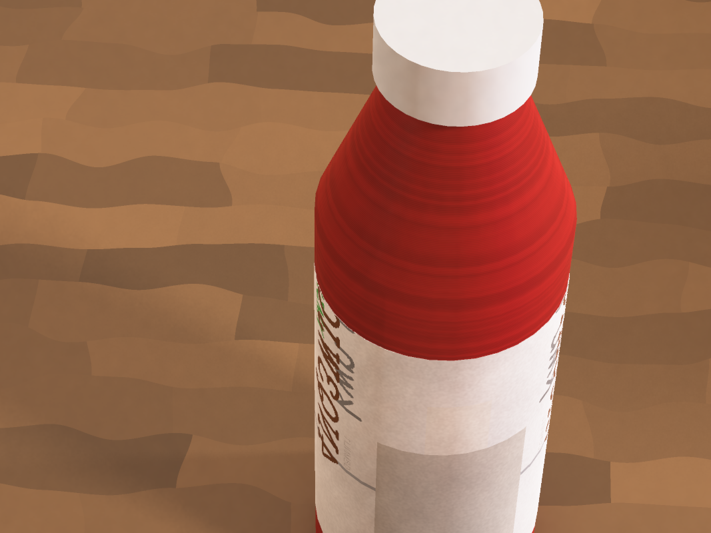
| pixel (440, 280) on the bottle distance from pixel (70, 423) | 15.5 cm. |
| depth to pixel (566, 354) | 51.7 cm. |
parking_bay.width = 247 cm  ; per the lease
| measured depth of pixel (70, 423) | 50.1 cm. |
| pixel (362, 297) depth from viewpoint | 38.6 cm. |
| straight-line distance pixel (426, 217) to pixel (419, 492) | 7.7 cm. |
